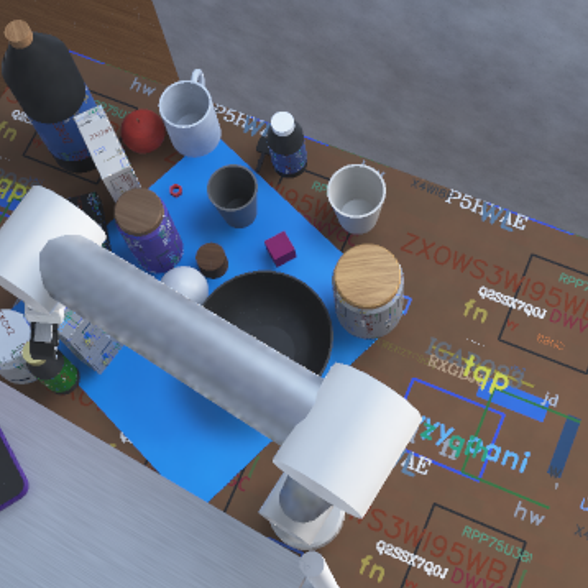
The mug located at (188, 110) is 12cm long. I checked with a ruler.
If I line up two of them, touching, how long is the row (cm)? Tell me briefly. It works out to 24cm.
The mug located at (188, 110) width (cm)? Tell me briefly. 8cm
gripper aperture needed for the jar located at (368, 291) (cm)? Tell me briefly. 9cm wide.
